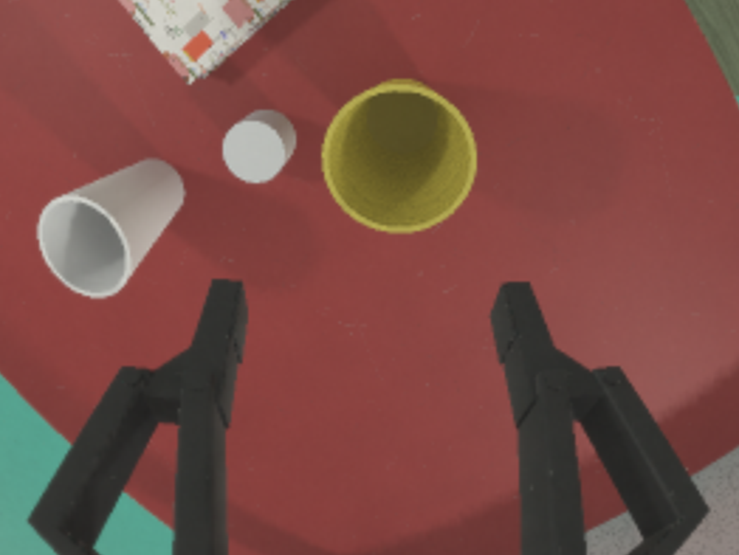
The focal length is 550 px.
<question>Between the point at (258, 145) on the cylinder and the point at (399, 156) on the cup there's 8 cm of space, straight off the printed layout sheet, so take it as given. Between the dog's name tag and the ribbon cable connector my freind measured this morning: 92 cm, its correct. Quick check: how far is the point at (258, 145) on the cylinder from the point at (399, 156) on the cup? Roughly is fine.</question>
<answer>8 cm</answer>
